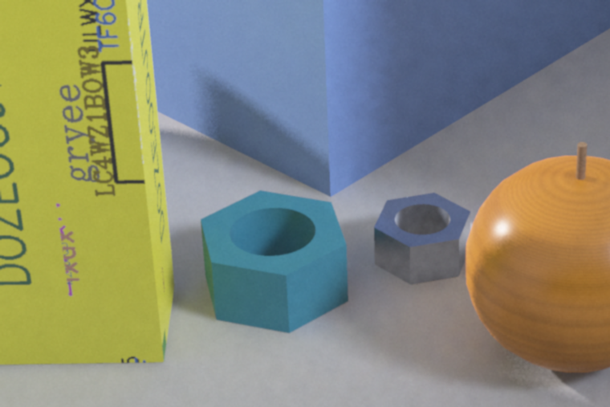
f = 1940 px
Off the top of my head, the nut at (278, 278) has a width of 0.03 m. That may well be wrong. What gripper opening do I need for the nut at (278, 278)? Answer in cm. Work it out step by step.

Distance from the camera: about 54.9 cm
Endpoints: (205, 267), (346, 255)
Apparent size = sqrt((346 - 205)^2 + (267 - 255)^2) = 142 px
Real size = distance from the camera * apparent size / focal length = 54.9 * 142 / 1940 = 4.0 cm
